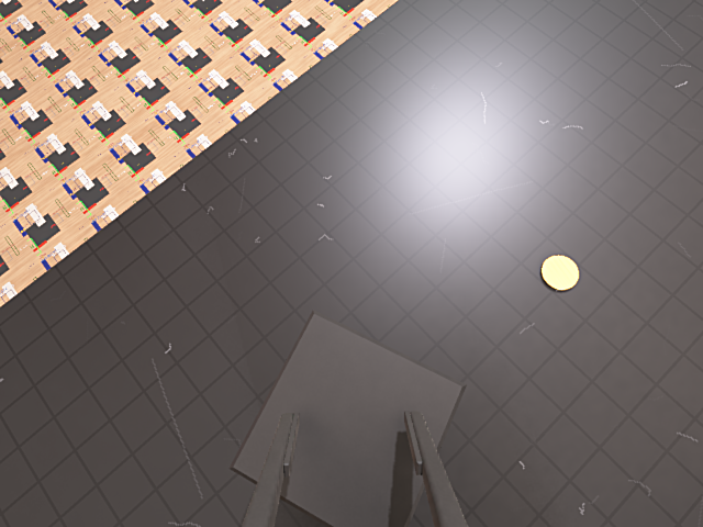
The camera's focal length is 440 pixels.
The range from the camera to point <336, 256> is 23.7 cm.
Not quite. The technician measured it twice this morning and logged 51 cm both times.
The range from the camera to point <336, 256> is 51 cm.
